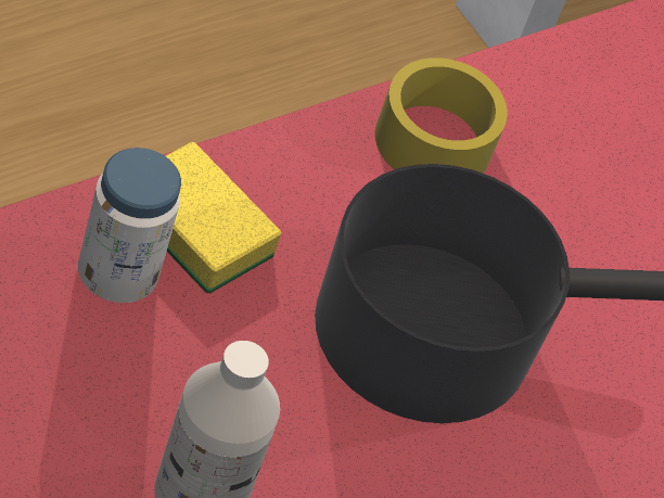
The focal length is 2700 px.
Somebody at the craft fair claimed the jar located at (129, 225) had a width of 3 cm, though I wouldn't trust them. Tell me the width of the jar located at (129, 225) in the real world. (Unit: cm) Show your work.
Depth ≈ 193.7 cm
Endpoints: (89, 215), (170, 235)
Size in pixels = √((170 - 89)² + (235 - 215)²) = 83 px
Physical size = depth · size in pixels / focal length = 193.7 · 83 / 2700 = 6.0 cm
